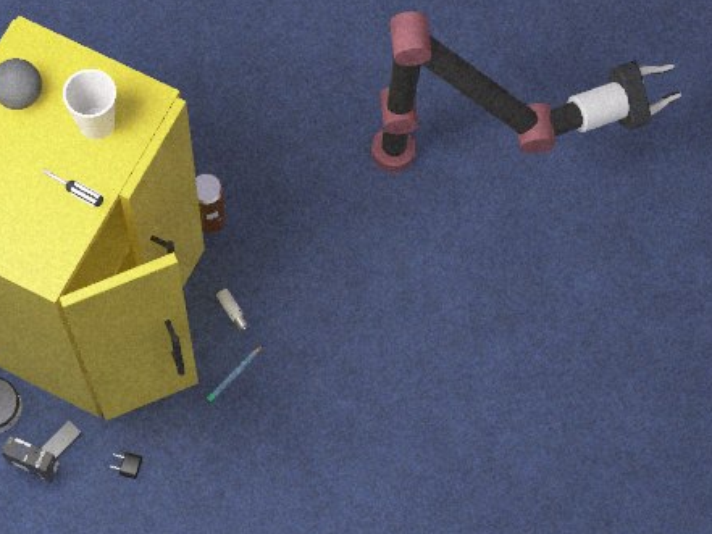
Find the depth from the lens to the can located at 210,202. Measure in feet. 8.7
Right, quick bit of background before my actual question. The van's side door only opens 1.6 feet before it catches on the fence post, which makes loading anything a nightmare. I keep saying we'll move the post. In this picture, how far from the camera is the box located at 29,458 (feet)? 8.4
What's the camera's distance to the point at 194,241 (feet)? 8.7
